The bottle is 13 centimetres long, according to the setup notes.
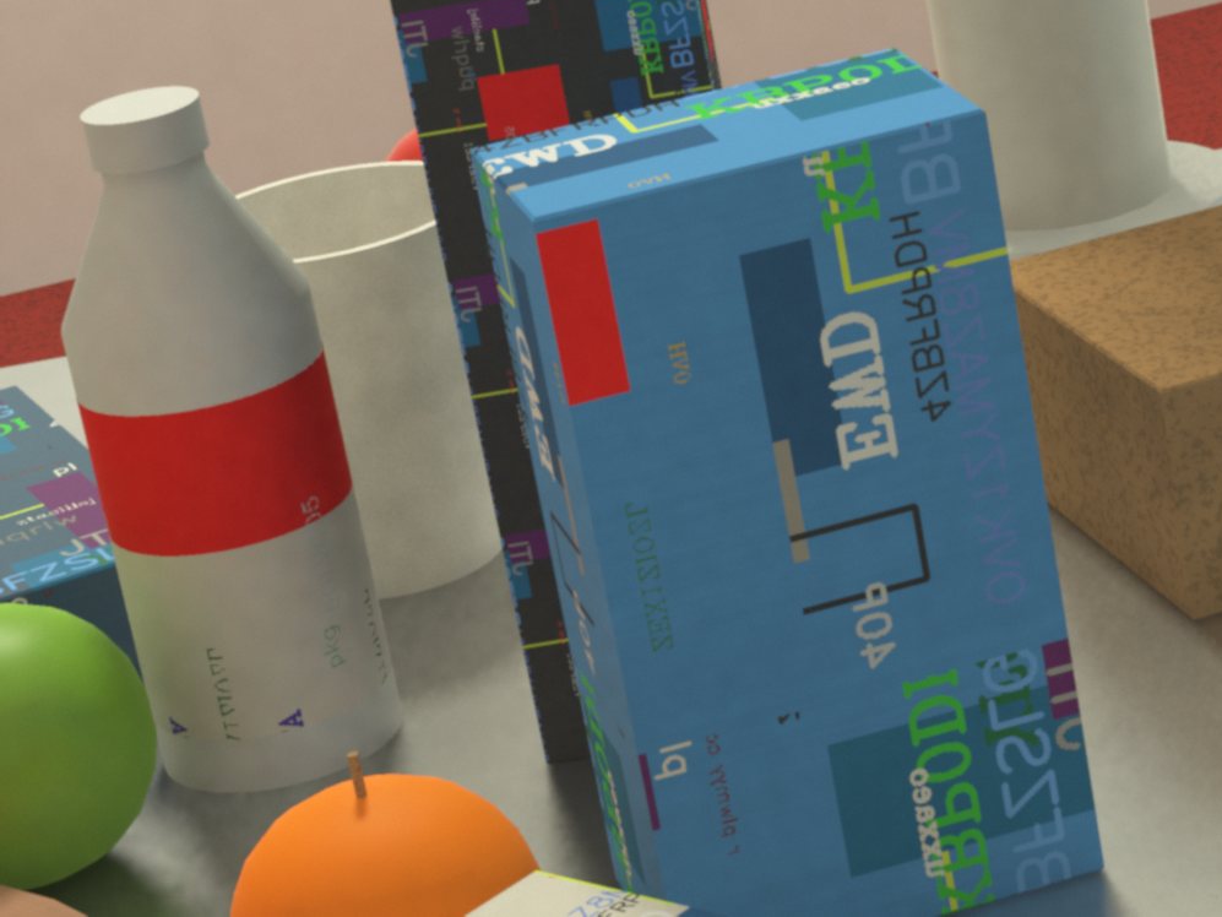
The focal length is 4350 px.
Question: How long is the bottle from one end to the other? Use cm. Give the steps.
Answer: Real size = 13.0 cm (from the question)
No estimate is needed, so the answer is 13.0 cm.
